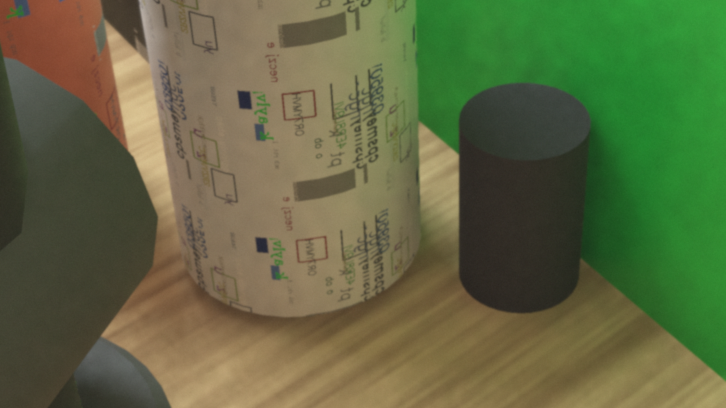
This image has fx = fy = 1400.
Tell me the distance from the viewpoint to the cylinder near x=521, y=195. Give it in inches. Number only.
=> 16.7
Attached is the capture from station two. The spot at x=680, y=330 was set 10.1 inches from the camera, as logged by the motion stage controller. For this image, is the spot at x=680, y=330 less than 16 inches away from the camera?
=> yes
